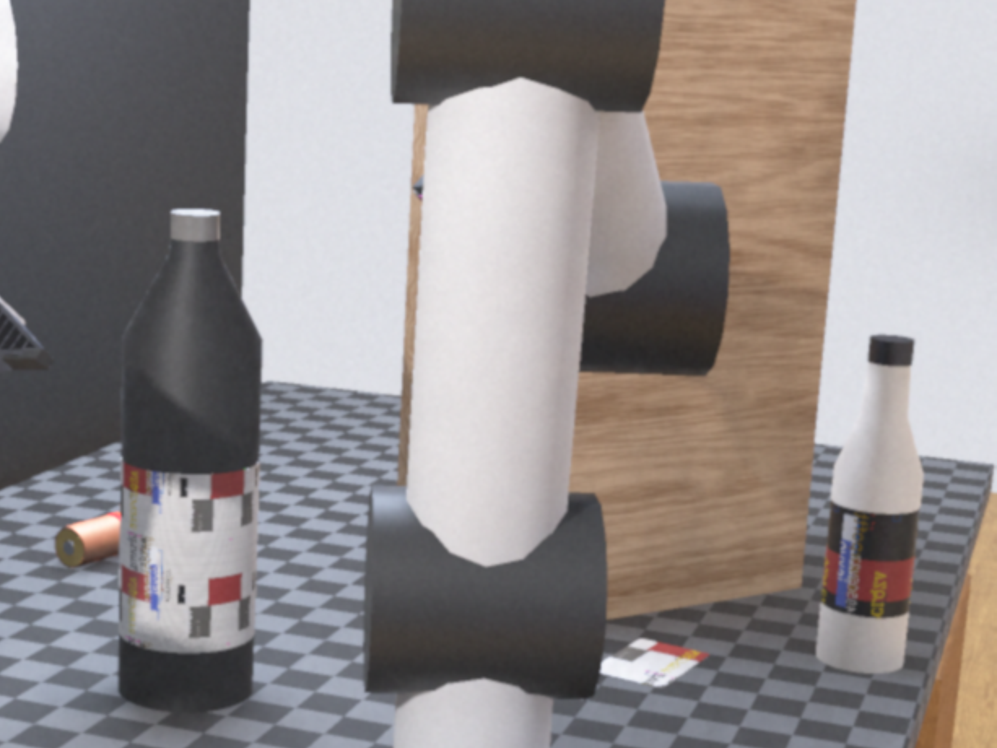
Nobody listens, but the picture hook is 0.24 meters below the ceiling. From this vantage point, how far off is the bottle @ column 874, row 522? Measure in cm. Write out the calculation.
True size: about 5.8 cm
Opposite edges: (832, 499), (920, 508)
Size in the image = sqrt((920 - 832)^2 + (508 - 499)^2) = 88 px
Focal length: about 1950 px
Distance from the camera = focal length * true size / size in the image = 1950 * 5.8 / 88 = 128.5 cm
